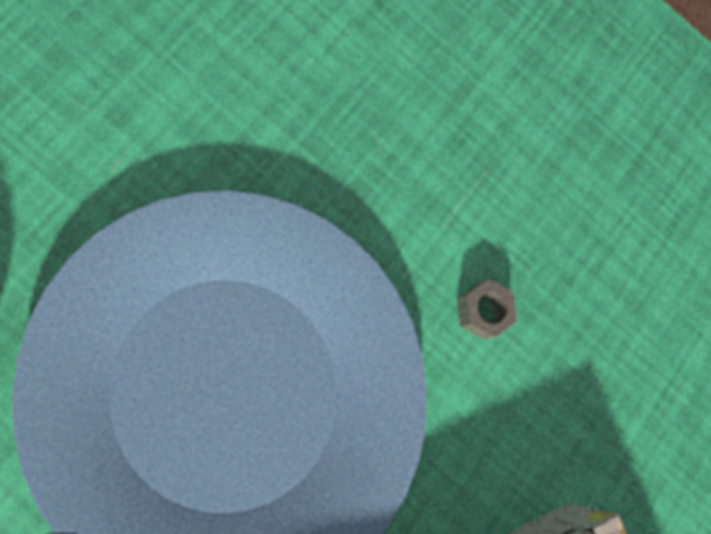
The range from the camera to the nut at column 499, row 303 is 16.3 inches.
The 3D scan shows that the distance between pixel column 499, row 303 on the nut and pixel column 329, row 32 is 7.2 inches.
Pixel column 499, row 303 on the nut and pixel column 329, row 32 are 7.2 inches apart.
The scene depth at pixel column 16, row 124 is 15.4 inches.
